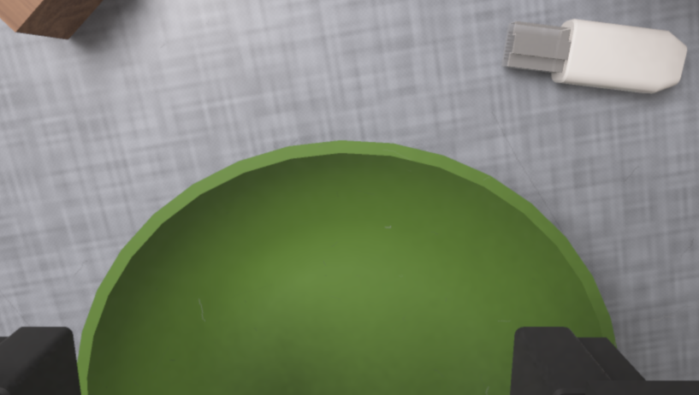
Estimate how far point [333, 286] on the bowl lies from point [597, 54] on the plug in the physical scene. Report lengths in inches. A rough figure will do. My estimate is 4 inches.
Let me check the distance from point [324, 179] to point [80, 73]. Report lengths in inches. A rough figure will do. ~3 inches
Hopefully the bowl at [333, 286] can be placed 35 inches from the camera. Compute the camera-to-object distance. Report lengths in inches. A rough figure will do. 7 inches, roughly.
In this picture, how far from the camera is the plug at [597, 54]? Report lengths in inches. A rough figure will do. I'd estimate 6 inches.
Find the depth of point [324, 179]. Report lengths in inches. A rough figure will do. Maybe 6 inches.
